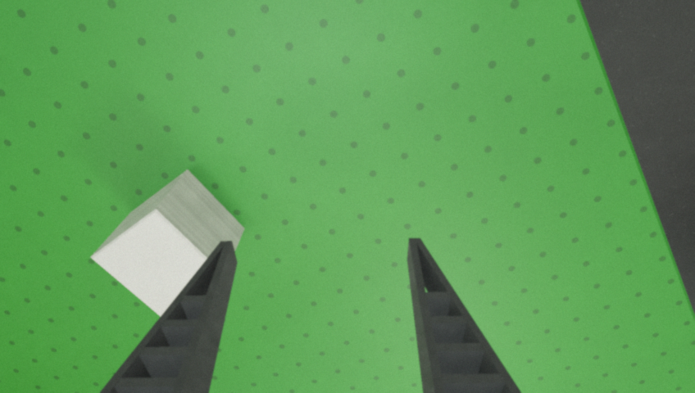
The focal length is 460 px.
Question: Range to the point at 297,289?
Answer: 277 millimetres.

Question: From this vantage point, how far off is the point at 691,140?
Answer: 1037 millimetres.

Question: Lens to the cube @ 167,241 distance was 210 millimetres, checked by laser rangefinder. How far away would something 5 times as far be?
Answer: 1050 millimetres.

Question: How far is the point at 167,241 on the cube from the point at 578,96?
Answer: 207 millimetres.

